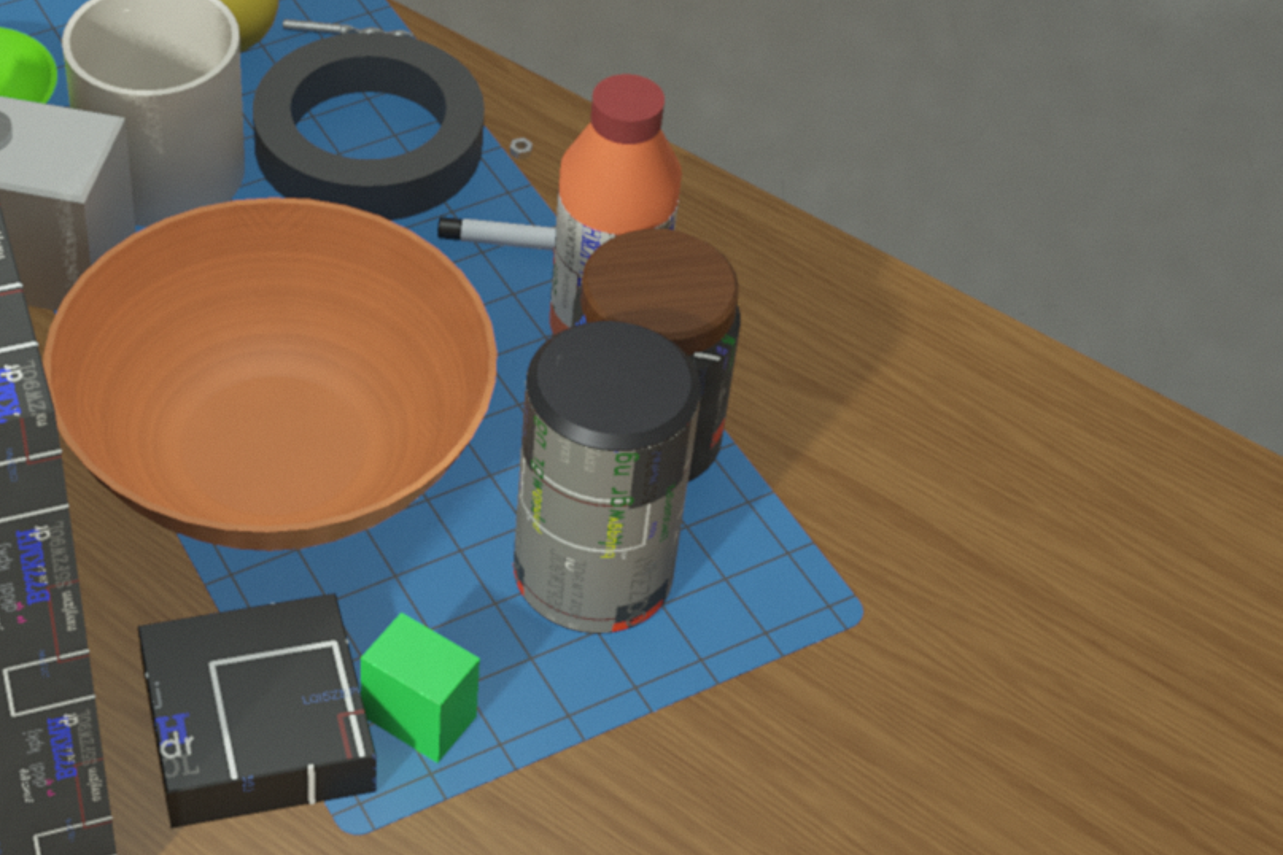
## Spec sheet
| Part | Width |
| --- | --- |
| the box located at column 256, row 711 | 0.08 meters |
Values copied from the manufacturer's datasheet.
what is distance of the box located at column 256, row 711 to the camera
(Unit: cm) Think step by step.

Real size = 8.0 cm (as stated)
Endpoints: (152, 727), (359, 691)
Apparent size = √((359 - 152)² + (727 - 691)²) = 210 px
Focal length ≈ 2410 px
Depth = focal length × real size / apparent size = 2410 × 8.0 / 210 = 91.8 cm
